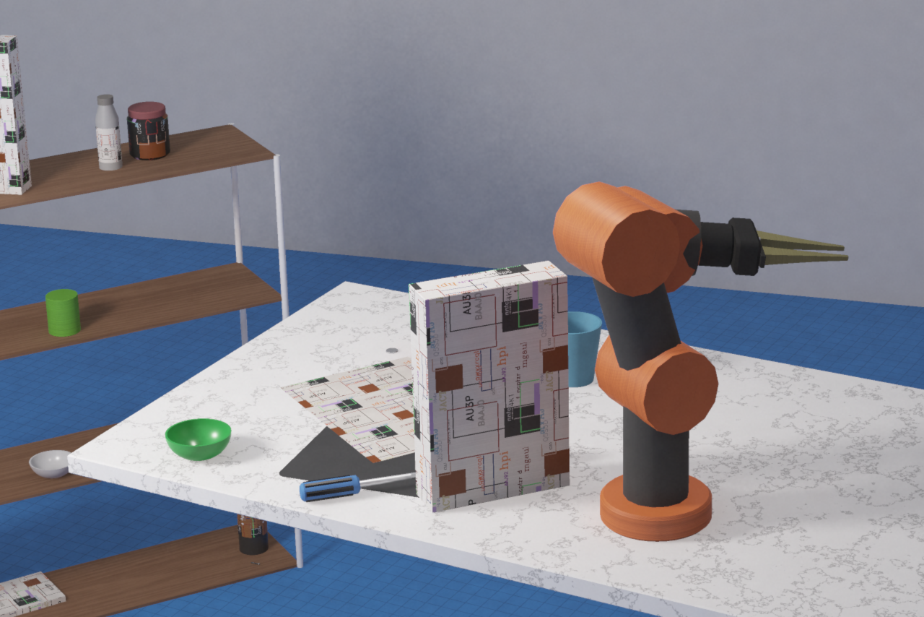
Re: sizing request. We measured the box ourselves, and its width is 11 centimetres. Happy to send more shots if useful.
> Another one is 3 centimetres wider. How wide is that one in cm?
14 centimetres
